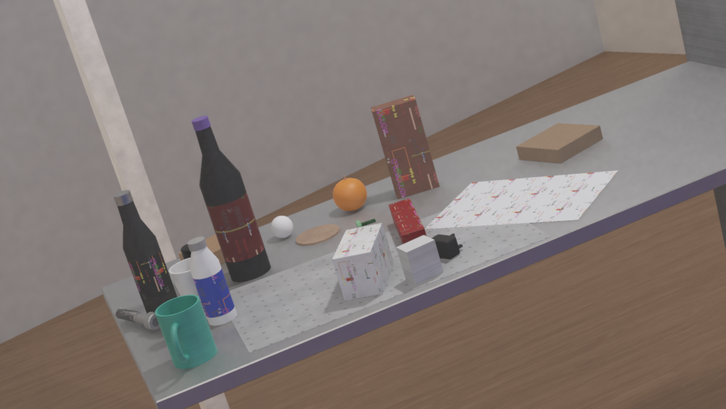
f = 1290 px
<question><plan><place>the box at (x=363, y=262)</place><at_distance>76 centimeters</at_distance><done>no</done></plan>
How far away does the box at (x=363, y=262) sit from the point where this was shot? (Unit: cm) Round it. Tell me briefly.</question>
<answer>The depth of the box at (x=363, y=262) is 207 centimeters.</answer>
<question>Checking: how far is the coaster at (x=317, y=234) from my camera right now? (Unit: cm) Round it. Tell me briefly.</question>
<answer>The depth of the coaster at (x=317, y=234) is 243 centimeters.</answer>
